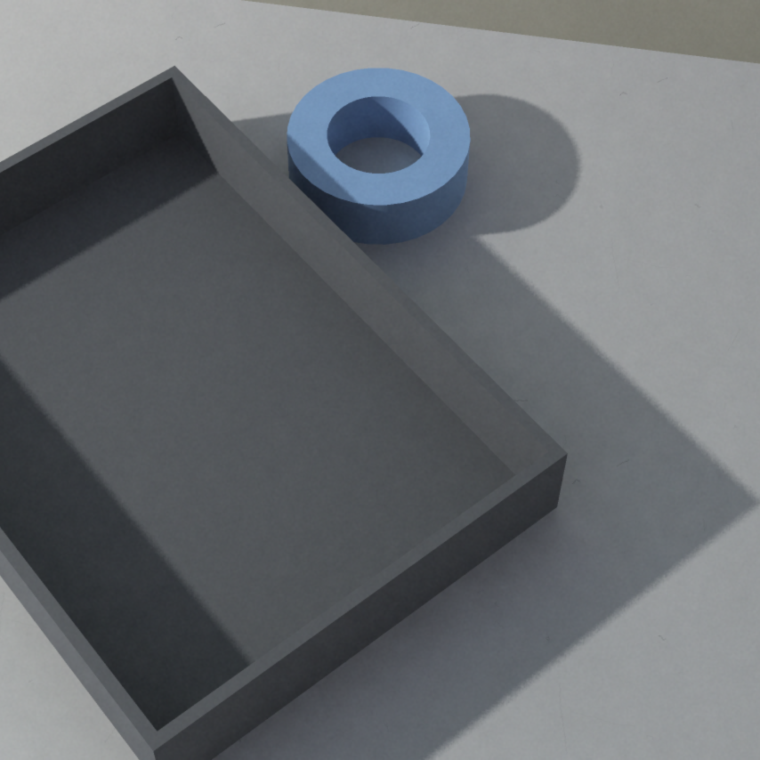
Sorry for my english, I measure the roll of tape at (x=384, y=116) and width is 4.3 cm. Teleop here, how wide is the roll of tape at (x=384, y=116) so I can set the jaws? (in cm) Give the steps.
Actual size = 4.3 cm (your figure)
There's nothing to calculate: the width is 4.3 cm.
